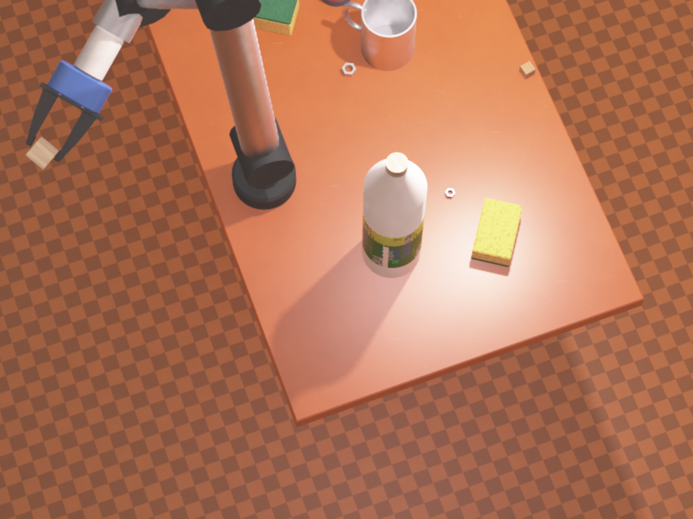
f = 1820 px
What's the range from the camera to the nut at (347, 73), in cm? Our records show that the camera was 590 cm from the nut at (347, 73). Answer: 590 cm.
